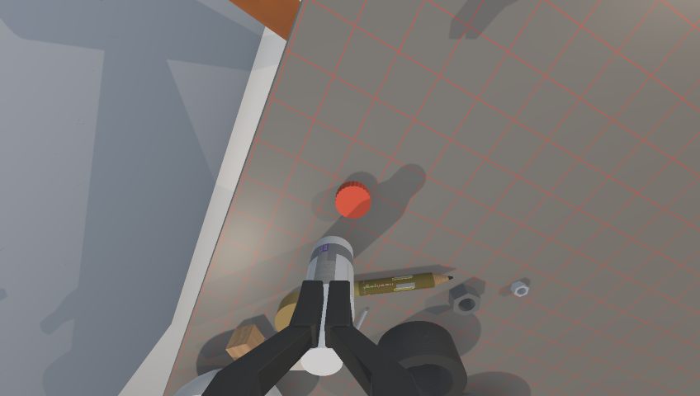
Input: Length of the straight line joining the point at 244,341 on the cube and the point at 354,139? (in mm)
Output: Approx. 286 mm.
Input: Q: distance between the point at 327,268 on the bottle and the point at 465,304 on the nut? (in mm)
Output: Approx. 201 mm.
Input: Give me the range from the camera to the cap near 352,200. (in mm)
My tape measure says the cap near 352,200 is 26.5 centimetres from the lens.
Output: 265 mm.
